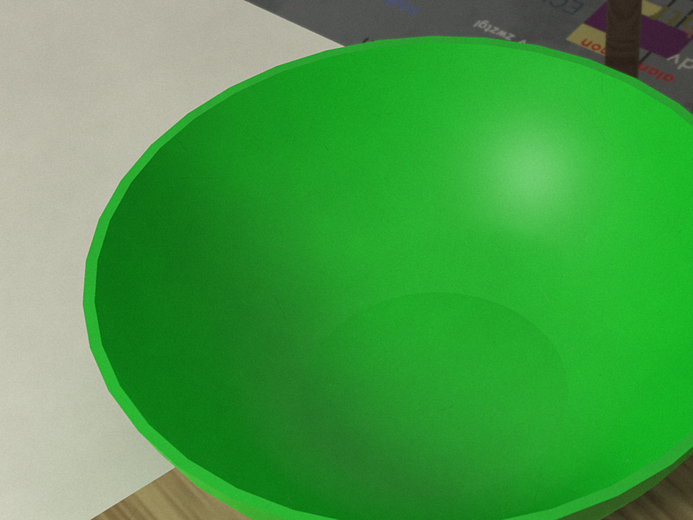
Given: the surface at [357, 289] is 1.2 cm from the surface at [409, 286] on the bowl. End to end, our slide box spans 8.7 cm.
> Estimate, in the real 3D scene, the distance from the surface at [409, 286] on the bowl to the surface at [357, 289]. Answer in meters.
0.012 meters.
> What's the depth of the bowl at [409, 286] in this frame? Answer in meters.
0.44 meters.
